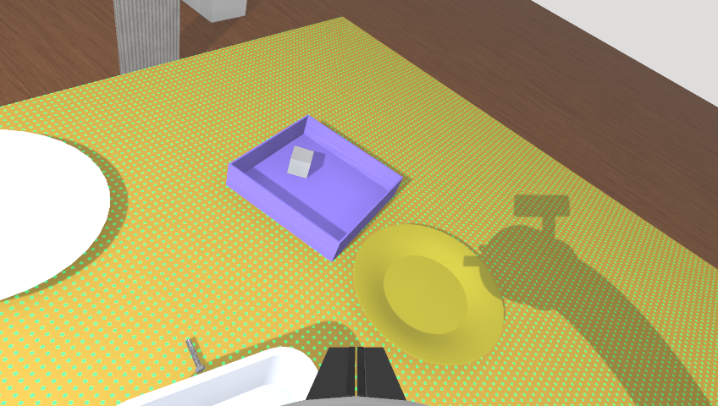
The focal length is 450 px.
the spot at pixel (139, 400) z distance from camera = 31.9 centimeters
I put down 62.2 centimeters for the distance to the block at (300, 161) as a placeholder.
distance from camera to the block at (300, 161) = 59.3 centimeters
